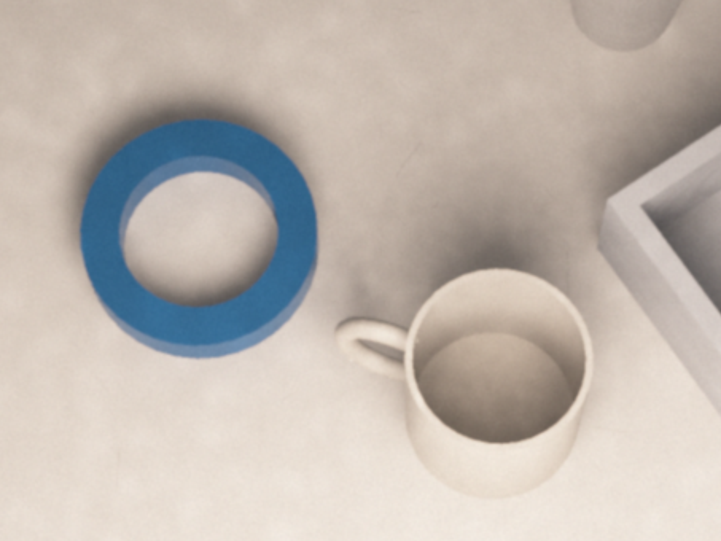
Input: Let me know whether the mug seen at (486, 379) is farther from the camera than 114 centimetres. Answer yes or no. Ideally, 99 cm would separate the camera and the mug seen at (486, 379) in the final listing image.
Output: yes
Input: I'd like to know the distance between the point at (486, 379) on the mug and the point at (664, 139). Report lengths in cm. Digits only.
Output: 15
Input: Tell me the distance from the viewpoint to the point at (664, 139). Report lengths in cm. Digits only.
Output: 138
